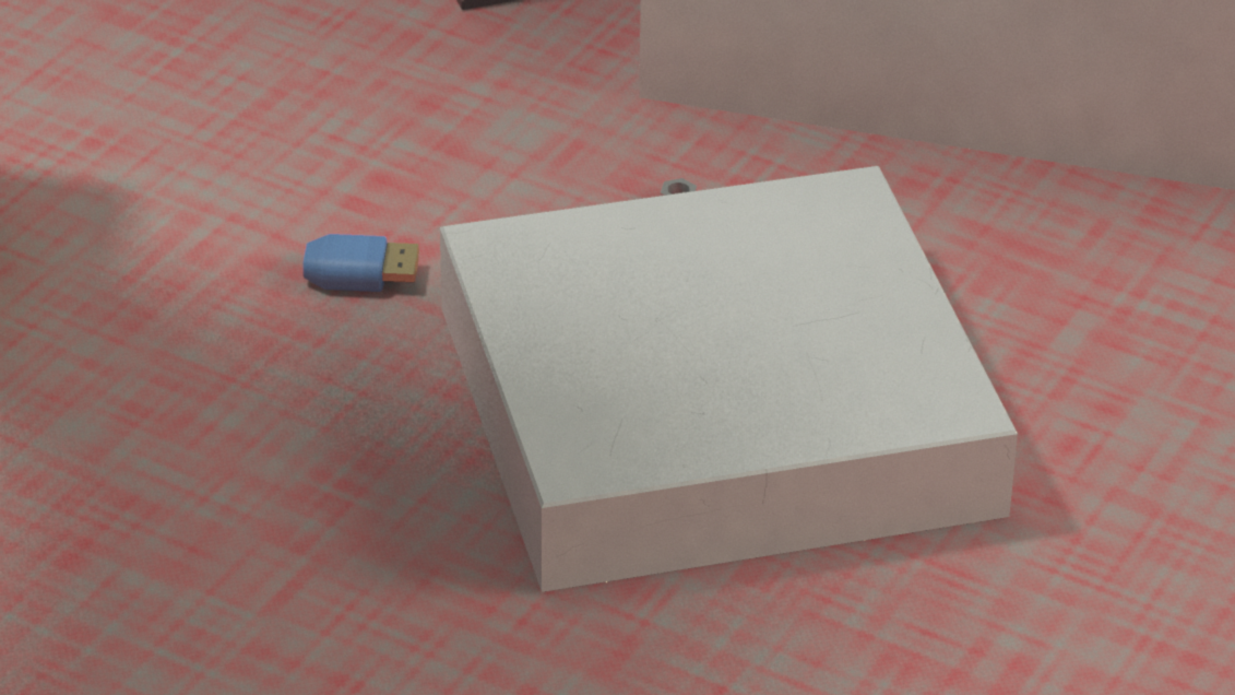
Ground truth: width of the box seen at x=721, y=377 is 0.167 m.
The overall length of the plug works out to 0.04 m.
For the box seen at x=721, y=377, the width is 0.167 m.
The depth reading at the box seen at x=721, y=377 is 1.288 m.
